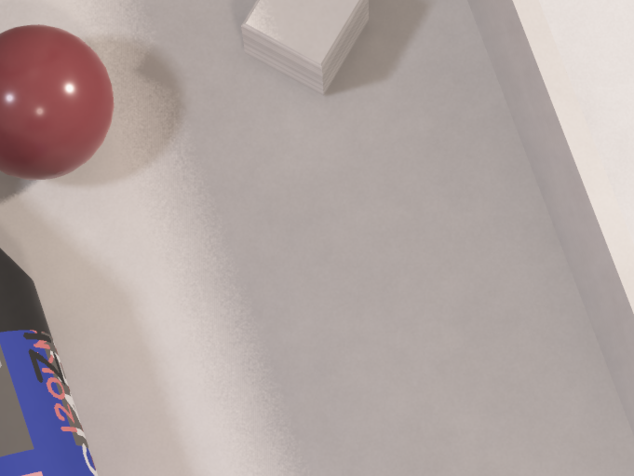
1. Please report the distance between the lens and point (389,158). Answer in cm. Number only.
79.3
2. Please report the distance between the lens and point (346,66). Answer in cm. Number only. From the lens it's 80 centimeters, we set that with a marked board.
80
